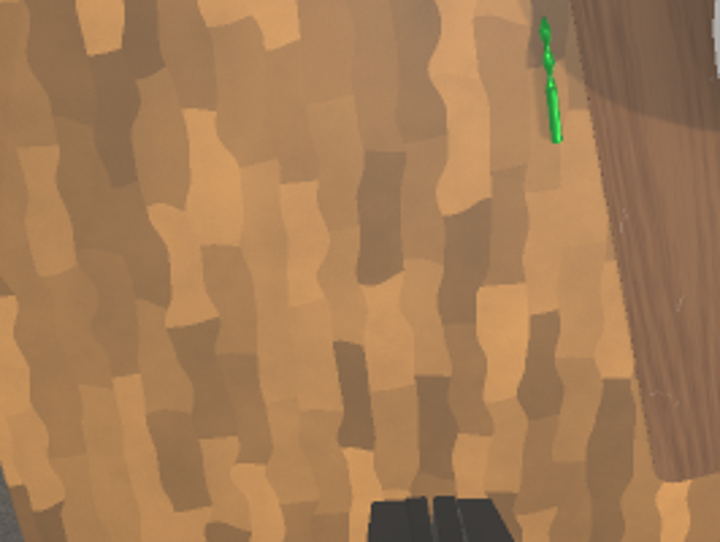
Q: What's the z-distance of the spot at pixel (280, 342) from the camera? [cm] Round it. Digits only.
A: 41
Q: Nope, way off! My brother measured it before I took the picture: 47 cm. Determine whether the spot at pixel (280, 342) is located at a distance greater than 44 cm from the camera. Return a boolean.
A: True
